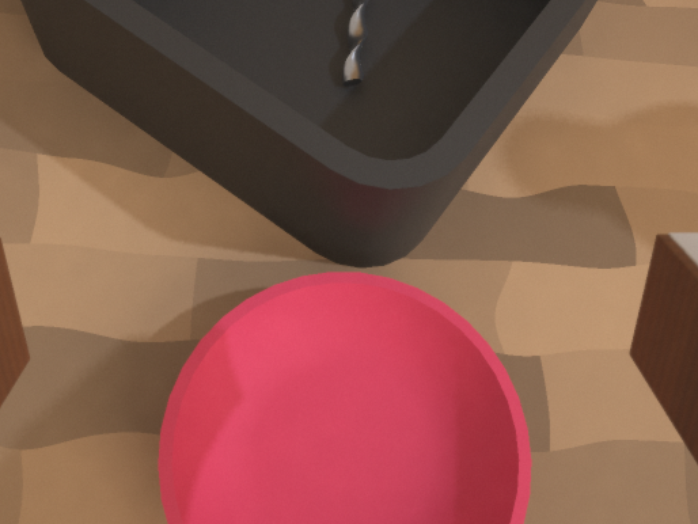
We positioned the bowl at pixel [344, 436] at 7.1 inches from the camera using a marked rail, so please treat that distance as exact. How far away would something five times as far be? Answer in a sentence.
That would be 35.5 inches.
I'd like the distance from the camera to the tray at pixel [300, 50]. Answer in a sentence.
Relative to the camera, the tray at pixel [300, 50] sits at a depth of 8.8 inches.
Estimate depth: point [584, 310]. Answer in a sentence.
The distance from the camera to point [584, 310] is 8.1 inches.
